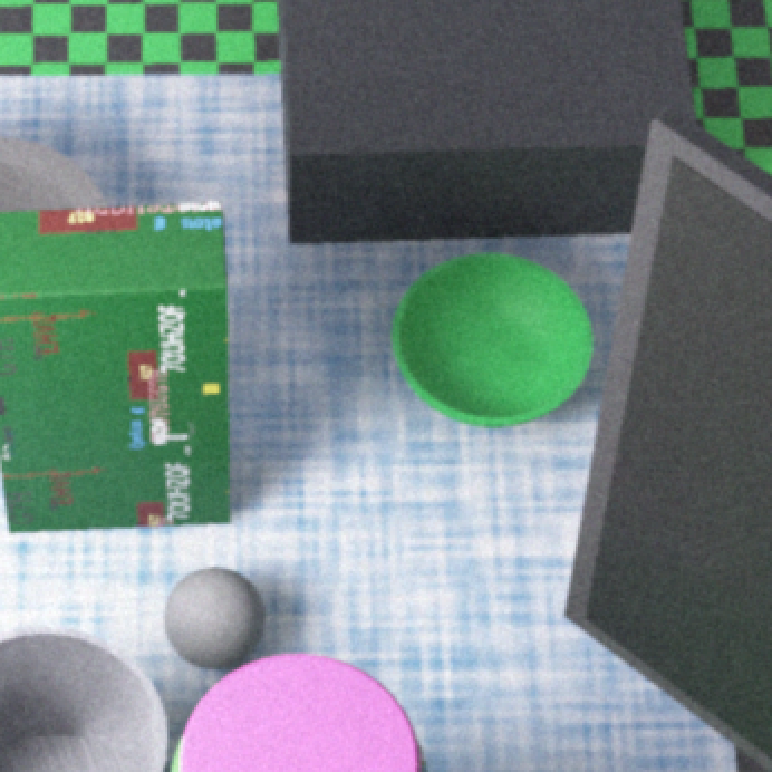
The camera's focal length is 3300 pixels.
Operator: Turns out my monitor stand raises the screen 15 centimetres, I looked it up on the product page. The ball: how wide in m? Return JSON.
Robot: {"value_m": 0.04}
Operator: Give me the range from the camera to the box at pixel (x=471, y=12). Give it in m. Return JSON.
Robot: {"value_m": 1.39}
